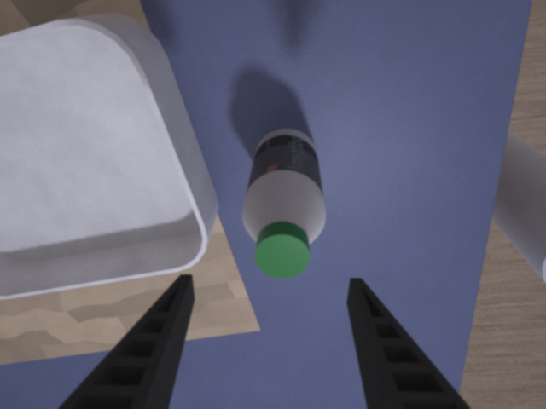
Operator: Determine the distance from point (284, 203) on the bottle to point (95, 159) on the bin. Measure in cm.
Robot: 19.4 centimetres
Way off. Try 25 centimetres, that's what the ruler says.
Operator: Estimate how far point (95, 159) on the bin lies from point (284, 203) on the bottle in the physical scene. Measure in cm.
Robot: 25 centimetres
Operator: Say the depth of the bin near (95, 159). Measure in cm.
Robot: 41.3 centimetres
